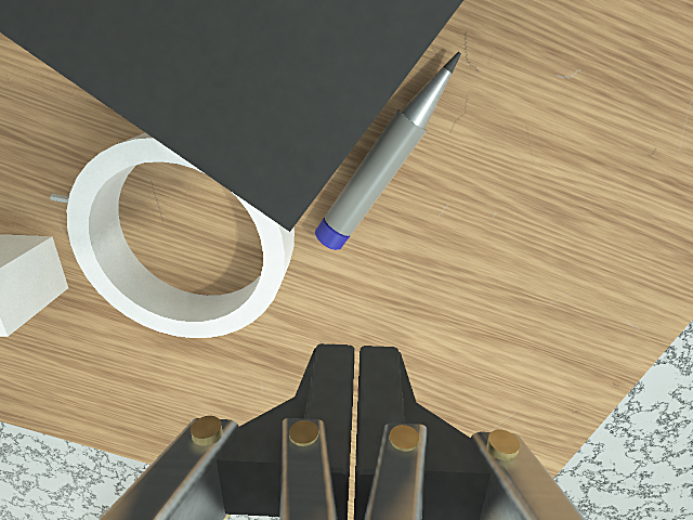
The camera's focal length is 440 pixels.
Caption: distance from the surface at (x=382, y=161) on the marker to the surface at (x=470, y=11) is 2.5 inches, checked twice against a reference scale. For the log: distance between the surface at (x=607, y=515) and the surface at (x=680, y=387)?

21.5 inches.

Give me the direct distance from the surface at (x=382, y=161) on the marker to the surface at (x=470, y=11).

2.5 inches.

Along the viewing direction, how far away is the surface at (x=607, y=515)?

55.9 inches.

